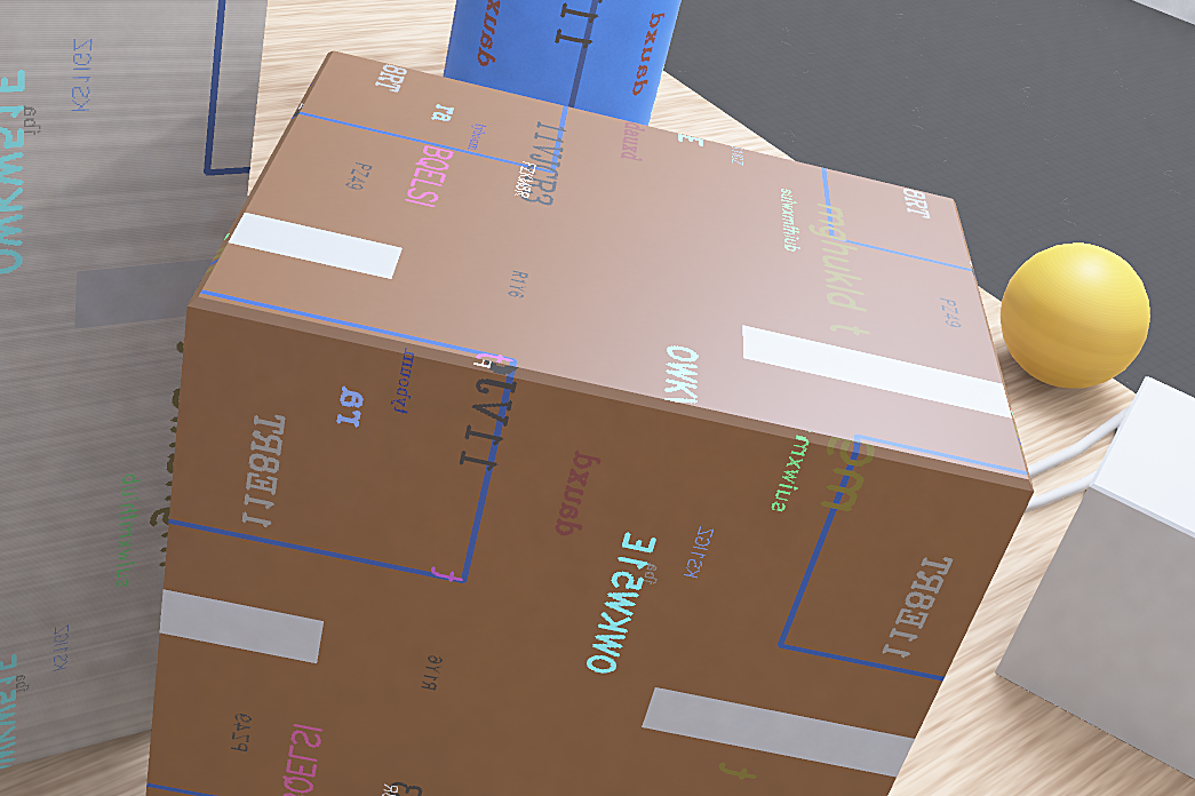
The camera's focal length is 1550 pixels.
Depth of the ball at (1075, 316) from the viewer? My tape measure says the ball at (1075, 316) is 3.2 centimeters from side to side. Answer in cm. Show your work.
Physical span = 3.2 cm (given)
Edges: (1000, 315), (1149, 315)
Span in pixels = 1149 − 1000 = 149 px
Distance = focal length × physical span / span in pixels = 1550 × 3.2 / 149 = 33.3 cm
